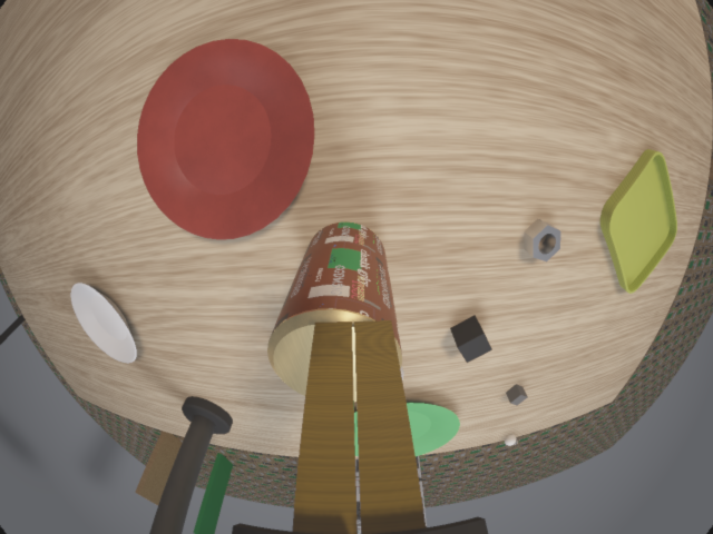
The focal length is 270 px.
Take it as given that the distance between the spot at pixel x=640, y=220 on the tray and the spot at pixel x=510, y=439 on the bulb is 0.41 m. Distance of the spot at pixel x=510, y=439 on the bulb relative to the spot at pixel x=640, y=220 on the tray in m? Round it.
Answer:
0.41 m.
